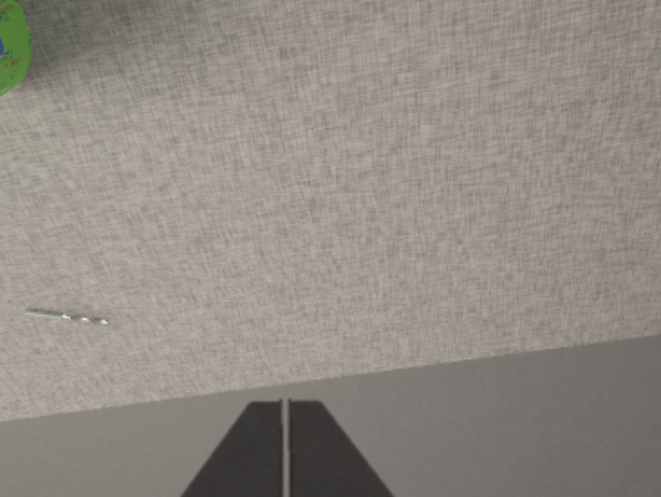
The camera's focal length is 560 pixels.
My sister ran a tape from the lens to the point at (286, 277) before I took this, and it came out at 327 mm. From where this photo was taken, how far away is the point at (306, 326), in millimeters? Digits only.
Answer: 347
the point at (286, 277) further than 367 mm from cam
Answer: nope
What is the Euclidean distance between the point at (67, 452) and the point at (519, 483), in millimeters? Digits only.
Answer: 1145
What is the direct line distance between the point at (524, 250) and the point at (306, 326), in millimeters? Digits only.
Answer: 136
